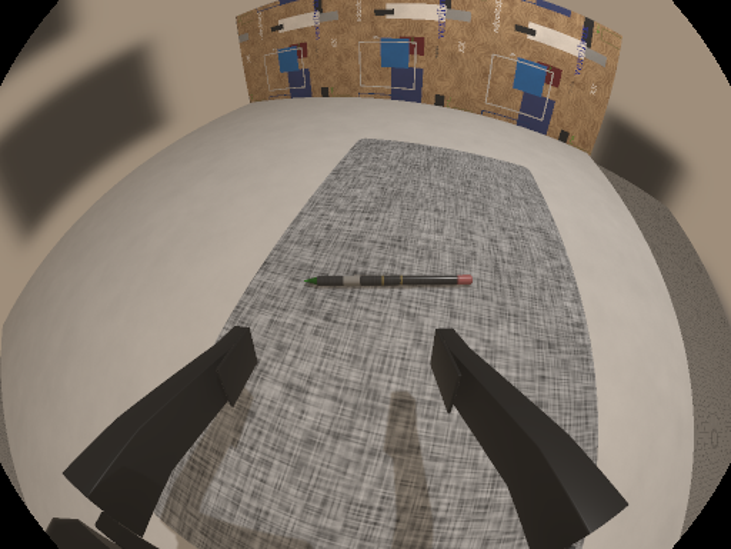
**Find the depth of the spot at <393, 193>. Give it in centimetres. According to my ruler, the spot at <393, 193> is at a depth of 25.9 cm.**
That's 25.9 cm.

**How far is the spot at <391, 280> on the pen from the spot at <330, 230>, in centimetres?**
I get 7.9 cm.

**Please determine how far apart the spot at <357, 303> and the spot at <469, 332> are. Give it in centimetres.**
It comes to 7.7 cm.

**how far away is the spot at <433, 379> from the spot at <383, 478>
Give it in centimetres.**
6.3 cm

